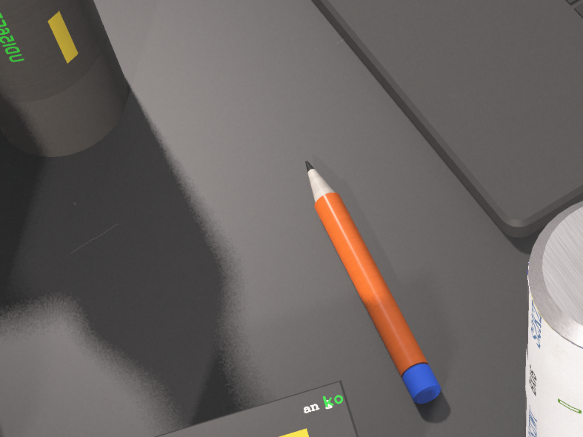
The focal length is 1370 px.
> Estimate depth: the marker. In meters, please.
About 0.535 m
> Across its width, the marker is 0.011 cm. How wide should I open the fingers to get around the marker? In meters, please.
I think there's been a mix-up: it looks like 0.011 m, not 0.011 cm.
